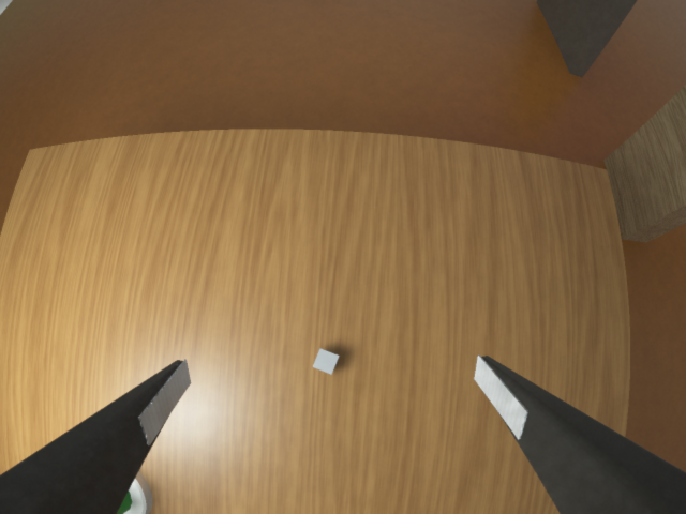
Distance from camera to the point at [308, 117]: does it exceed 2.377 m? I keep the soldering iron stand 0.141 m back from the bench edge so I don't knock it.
no

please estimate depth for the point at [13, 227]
Roughly 0.408 m from the viewpoint.

